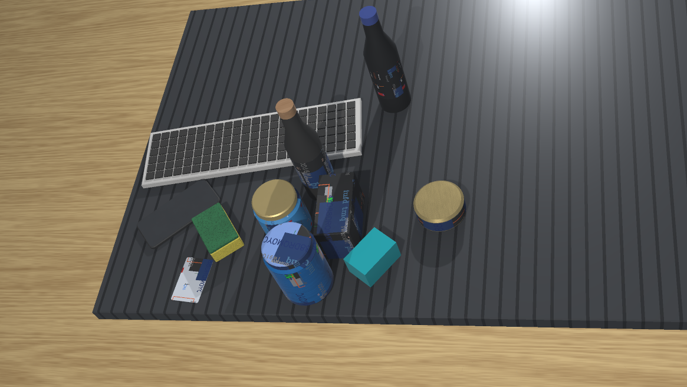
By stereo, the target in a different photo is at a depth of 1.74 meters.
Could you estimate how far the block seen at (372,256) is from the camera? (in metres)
1.42 meters.

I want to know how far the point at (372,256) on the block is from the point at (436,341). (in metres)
0.85 meters.

